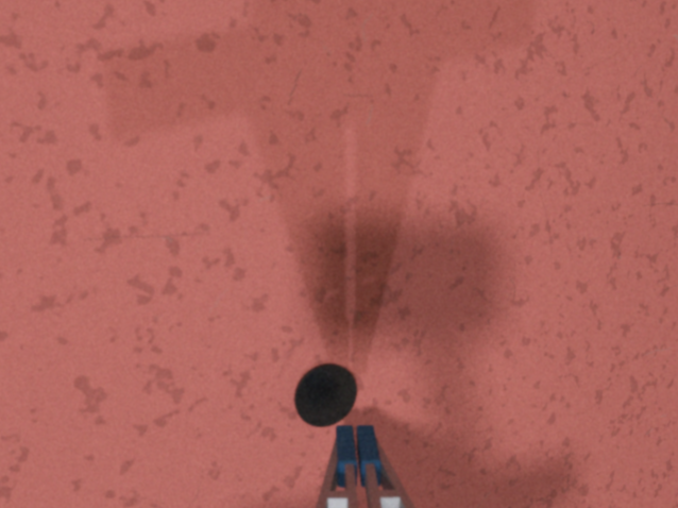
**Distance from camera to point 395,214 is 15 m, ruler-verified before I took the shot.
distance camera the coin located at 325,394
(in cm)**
15 cm.

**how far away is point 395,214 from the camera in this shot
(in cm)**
That 15 m doesn't fit this picture. I'd estimate 15.1 cm.

